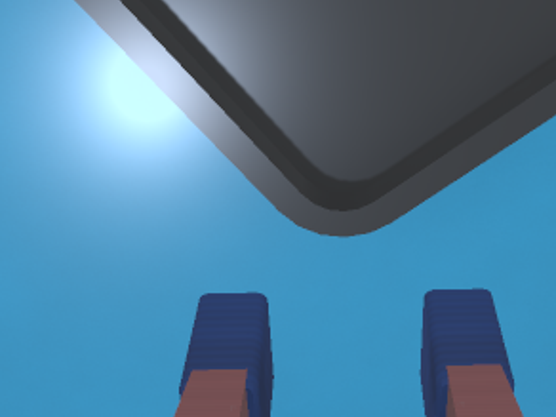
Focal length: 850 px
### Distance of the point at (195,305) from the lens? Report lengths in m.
Roughly 0.229 meters from the viewpoint.

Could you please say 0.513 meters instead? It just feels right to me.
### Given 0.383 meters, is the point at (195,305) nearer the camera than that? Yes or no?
yes

